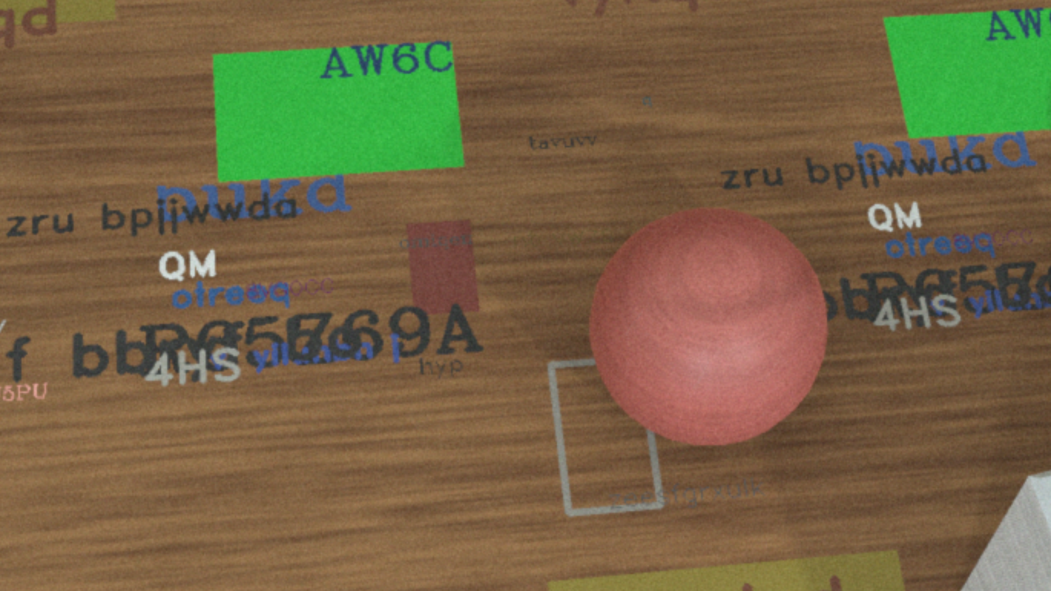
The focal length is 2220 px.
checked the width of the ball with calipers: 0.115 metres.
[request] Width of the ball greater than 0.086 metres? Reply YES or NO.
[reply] YES
